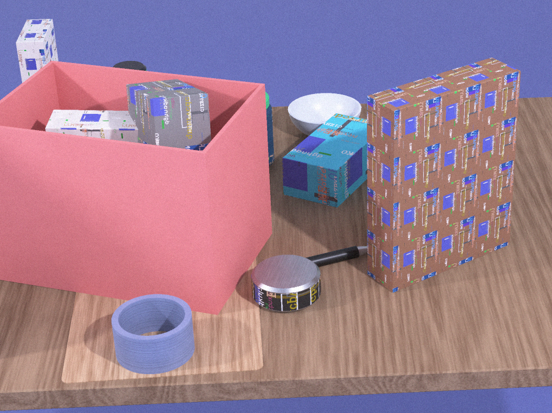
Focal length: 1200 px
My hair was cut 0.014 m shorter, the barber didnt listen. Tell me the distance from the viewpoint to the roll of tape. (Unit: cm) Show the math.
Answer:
Actual size ≈ 8.9 cm
Opposite edges: (114, 337), (193, 330)
Size in pixels = √((193 − 114)² + (337 − 330)²) = 79 px
Distance from the camera = focal length × actual size ÷ size in pixels = 1200 × 8.9 ÷ 79 = 135.2 cm
